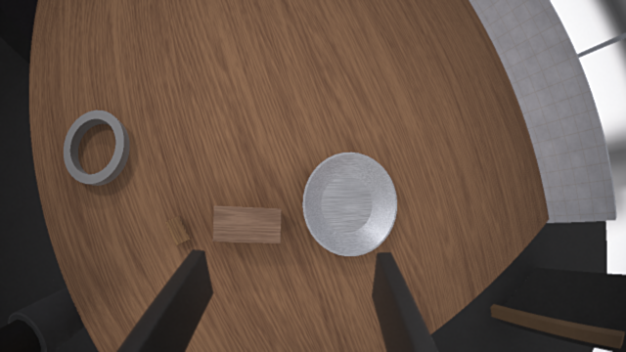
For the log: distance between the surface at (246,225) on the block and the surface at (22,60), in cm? Going straight from the surface at (246,225) on the block to the surface at (22,60) covers 166.8 centimeters.
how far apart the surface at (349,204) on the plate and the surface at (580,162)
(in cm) Measured in 3D, the distance from the surface at (349,204) on the plate to the surface at (580,162) is 62.4 centimeters.
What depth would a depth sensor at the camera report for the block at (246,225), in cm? The block at (246,225) is at a depth of 31.3 centimeters.
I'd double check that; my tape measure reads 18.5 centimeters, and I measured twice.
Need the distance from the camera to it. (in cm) The camera is separated from the block at (246,225) by 18.5 centimeters.
